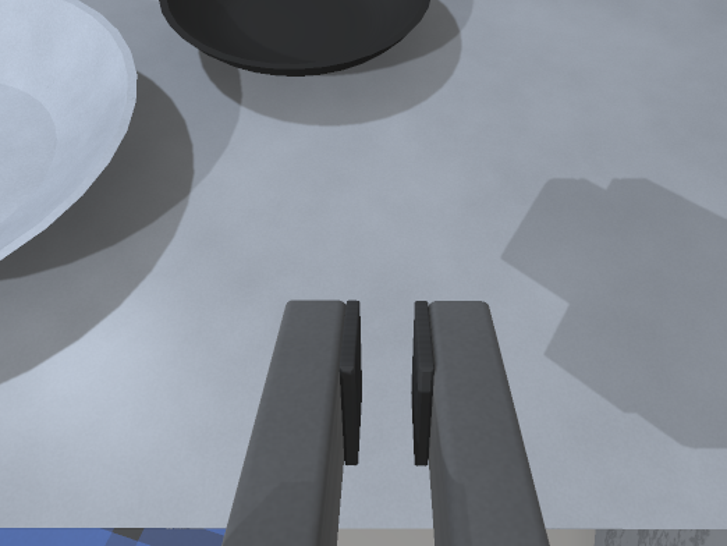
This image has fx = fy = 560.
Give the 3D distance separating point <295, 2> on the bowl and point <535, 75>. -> 11.1 cm
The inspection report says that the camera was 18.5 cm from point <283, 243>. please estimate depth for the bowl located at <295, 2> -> 25.3 cm
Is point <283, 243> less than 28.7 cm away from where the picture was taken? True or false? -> true
